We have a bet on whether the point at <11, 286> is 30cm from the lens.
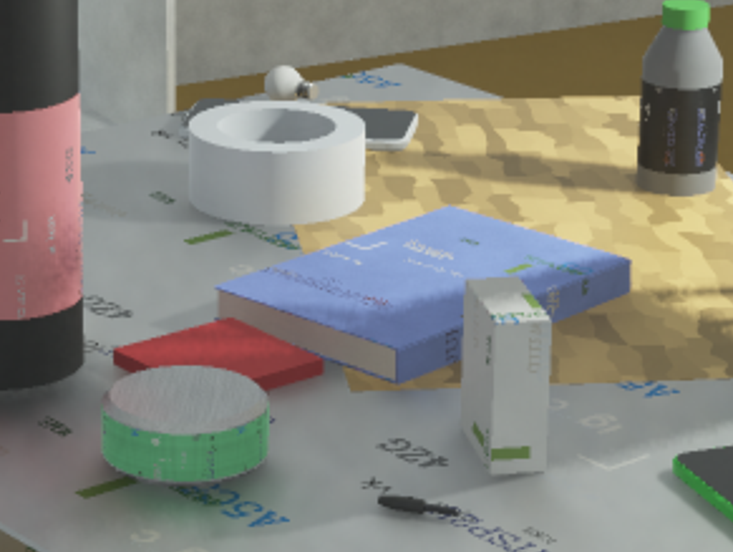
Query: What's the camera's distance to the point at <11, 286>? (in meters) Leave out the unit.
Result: 1.59
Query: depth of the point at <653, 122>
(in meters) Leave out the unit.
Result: 1.93
